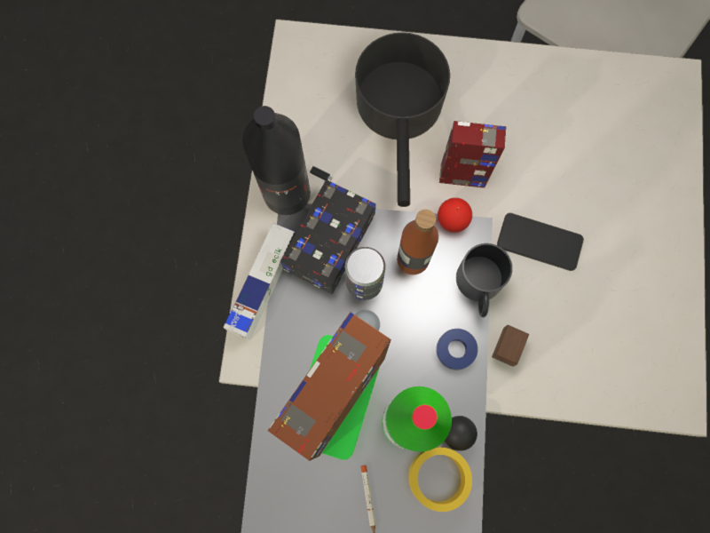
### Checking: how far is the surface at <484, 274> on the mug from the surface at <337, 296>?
26.4 centimeters

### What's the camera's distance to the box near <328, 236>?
117.8 centimeters

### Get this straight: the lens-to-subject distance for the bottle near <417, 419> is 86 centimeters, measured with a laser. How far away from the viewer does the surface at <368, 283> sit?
109.8 centimeters

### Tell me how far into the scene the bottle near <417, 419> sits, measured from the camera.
86 centimeters

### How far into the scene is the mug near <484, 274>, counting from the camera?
122.1 centimeters

